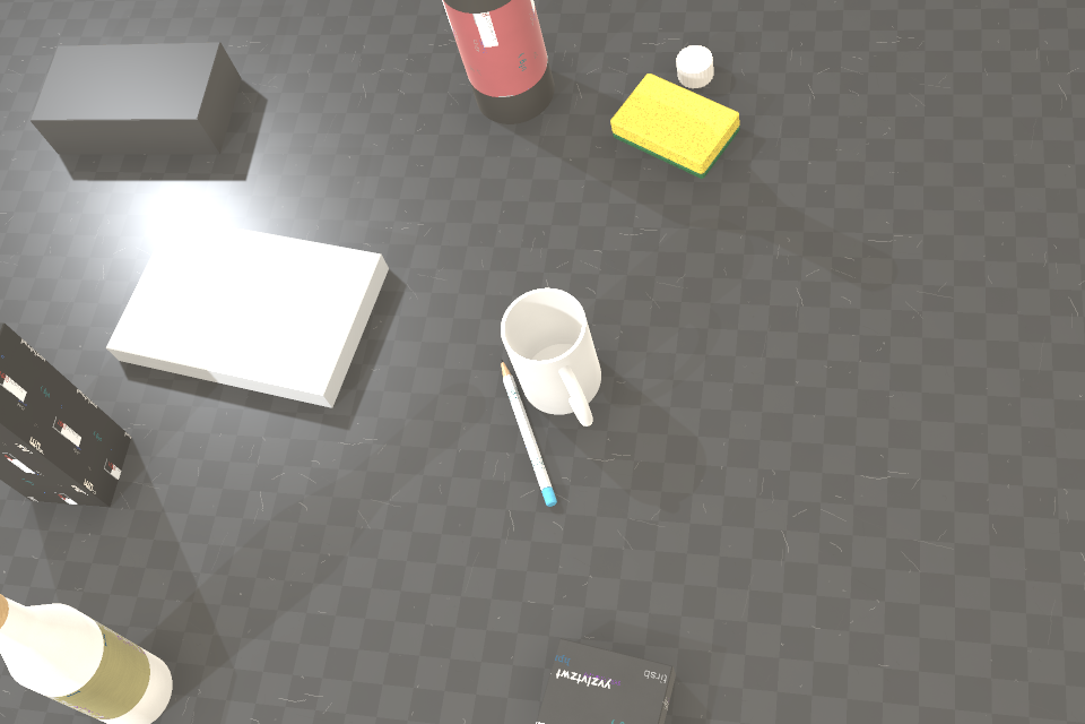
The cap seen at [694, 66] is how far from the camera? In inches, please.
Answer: 46
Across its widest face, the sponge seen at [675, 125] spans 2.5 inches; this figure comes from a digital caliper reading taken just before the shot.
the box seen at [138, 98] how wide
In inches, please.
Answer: 3.9
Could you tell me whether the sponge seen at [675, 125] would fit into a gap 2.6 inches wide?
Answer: Yes.
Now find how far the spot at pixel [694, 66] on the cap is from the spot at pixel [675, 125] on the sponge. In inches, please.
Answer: 2.6
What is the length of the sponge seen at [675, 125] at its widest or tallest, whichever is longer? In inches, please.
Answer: 3.8
